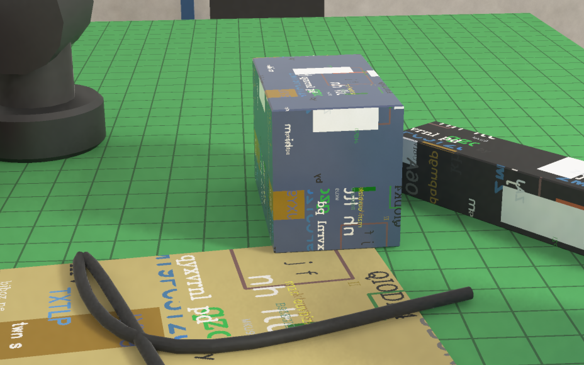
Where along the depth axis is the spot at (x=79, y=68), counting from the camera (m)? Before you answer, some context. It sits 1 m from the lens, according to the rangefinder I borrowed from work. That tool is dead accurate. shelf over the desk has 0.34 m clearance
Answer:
1 m
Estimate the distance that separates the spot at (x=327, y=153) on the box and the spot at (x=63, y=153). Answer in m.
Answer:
0.25 m
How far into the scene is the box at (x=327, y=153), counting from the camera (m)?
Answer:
0.56 m
